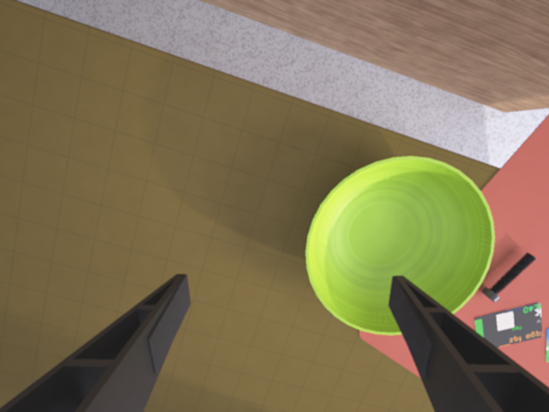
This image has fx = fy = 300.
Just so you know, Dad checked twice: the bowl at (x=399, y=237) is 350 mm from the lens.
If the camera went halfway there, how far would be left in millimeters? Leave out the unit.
175

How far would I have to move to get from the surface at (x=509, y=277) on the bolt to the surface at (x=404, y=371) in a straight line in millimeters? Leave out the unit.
181

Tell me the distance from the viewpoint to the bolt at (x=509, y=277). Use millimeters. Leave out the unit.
353

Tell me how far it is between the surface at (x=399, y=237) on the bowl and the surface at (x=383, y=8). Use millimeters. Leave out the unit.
675

